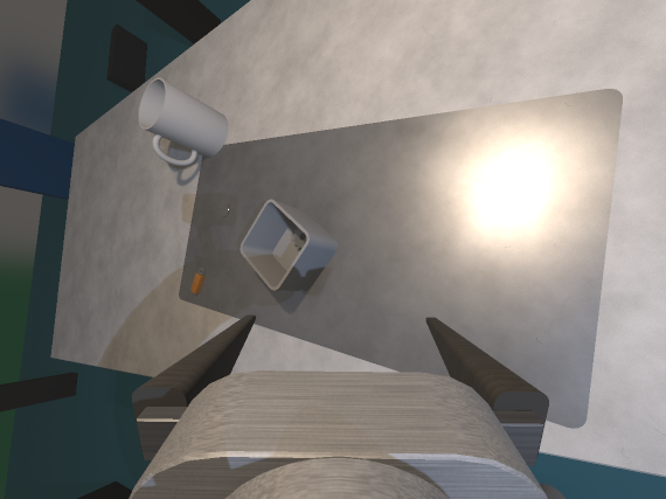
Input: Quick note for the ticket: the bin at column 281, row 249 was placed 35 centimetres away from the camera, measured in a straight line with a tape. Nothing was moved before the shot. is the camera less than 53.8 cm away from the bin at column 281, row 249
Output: yes
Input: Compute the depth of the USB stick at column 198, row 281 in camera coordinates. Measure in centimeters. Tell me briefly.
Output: 42 cm from the camera.
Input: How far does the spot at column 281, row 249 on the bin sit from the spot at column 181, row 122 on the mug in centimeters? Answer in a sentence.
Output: It comes to 21 cm.
